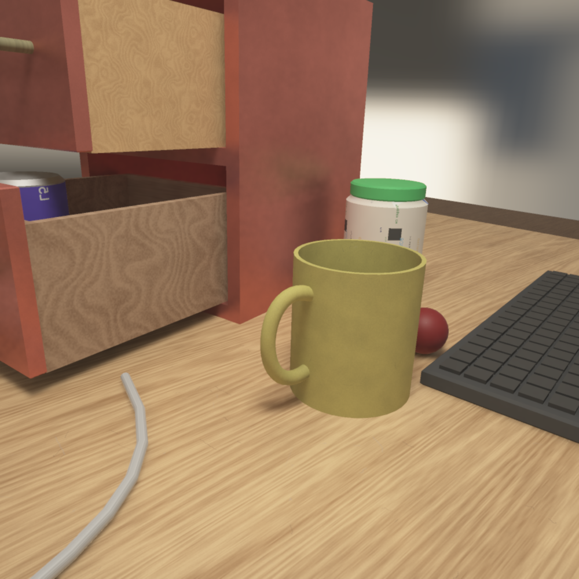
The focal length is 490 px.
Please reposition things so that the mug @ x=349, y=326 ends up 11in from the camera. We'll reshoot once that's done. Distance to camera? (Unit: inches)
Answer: 12.3in
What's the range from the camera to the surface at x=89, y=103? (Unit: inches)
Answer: 13in
